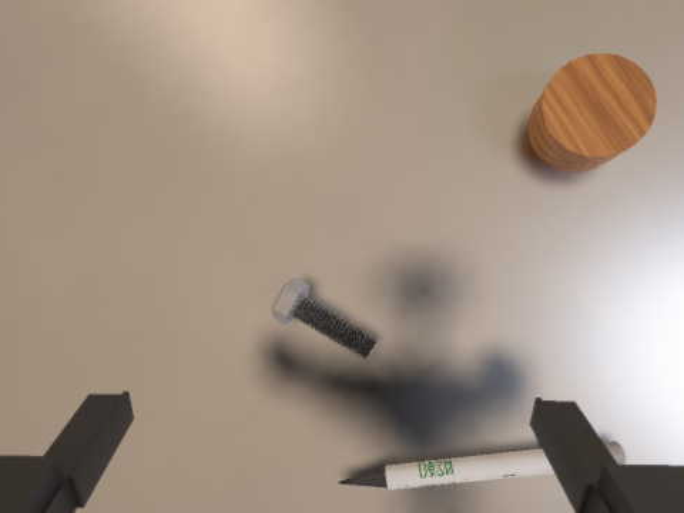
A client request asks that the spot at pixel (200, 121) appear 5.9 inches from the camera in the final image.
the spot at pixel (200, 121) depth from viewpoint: 7.9 inches.
